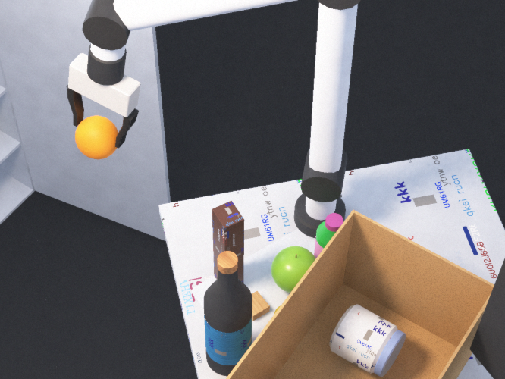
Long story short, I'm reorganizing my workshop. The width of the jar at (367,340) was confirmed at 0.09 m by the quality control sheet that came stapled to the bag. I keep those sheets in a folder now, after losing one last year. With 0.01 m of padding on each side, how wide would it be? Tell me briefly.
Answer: It works out to 0.11 m.
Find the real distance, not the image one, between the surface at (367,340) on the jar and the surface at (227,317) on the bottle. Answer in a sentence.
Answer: Going straight from the surface at (367,340) on the jar to the surface at (227,317) on the bottle covers 0.2 m.
